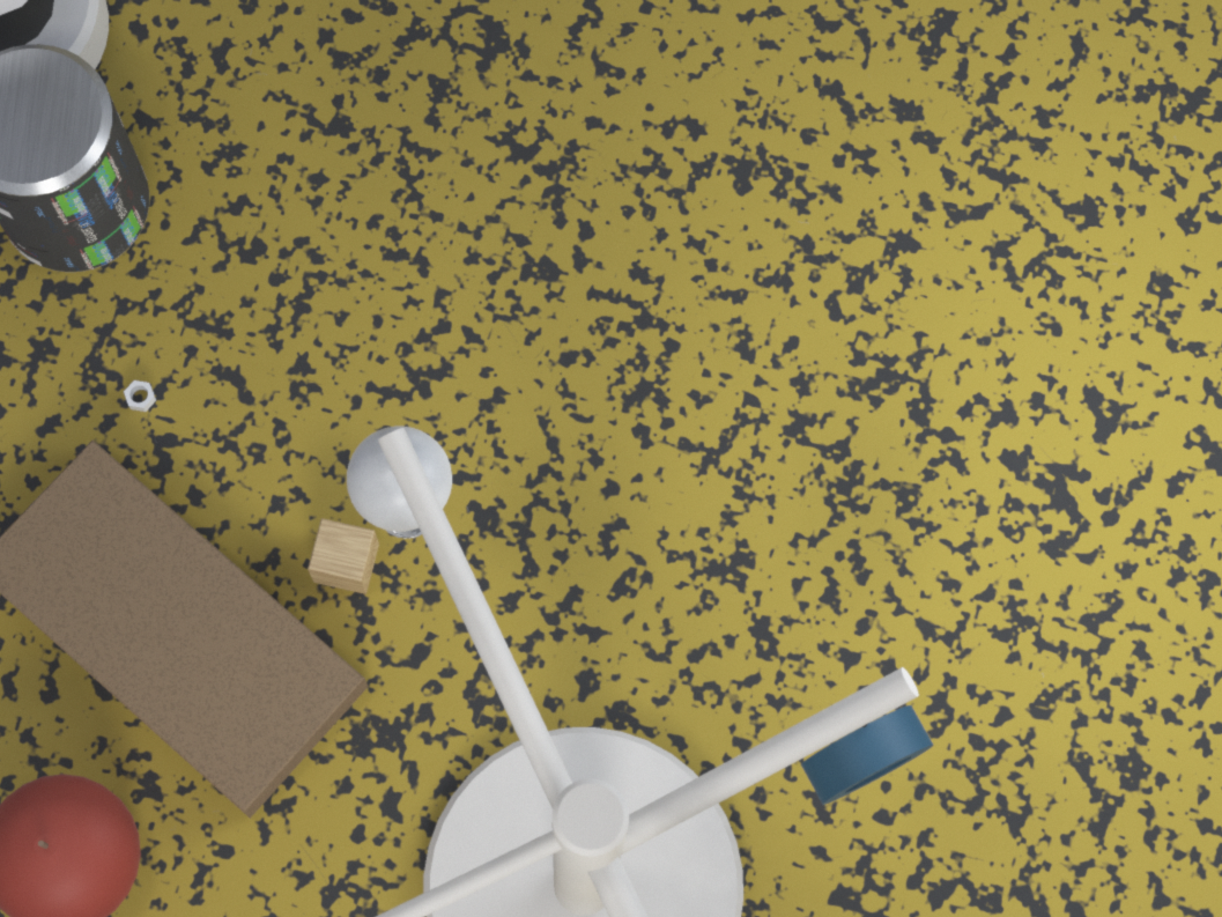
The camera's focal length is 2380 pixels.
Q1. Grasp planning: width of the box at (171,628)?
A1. 81 millimetres

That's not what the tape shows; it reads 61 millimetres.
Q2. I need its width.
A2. 61 millimetres

